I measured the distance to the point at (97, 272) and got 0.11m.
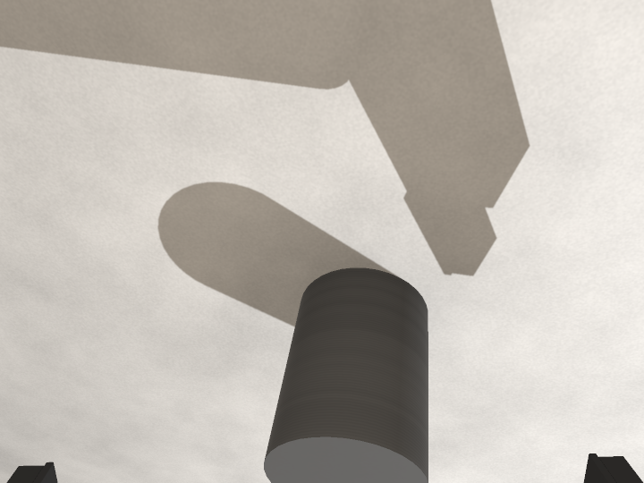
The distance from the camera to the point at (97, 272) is 0.11m.
